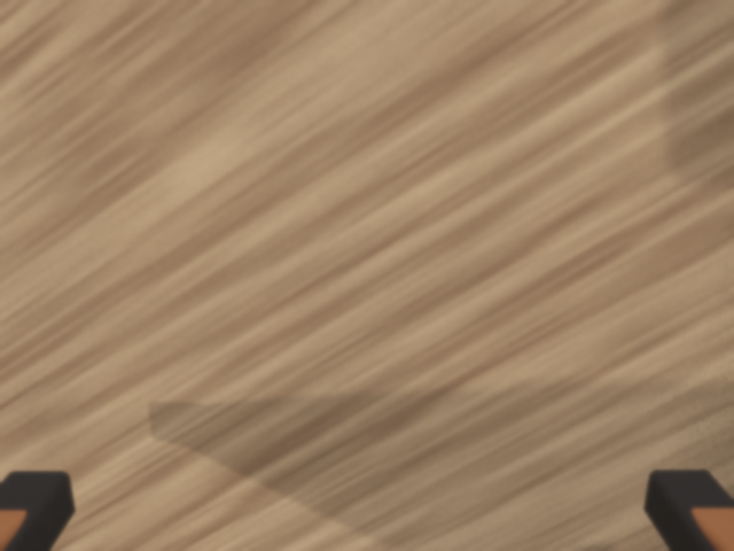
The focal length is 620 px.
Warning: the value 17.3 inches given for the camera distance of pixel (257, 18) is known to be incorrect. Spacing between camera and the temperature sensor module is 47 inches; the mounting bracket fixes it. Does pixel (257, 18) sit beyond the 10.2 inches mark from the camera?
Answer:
No.
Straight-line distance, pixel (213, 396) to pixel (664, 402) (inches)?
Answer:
3.1
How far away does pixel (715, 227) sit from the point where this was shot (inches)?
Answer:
3.9
